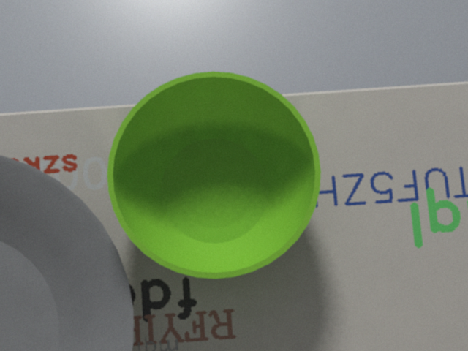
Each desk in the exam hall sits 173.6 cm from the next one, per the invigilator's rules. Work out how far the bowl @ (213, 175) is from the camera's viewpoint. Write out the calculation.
Real size: about 11.0 cm
Edge pixels: (139, 248), (287, 100)
Apparent size = sqrt((287 - 139)^2 + (248 - 100)^2) = 209 px
Focal length: about 1200 px
Distance = focal length * real size / apparent size = 1200 * 11.0 / 209 = 63.2 cm
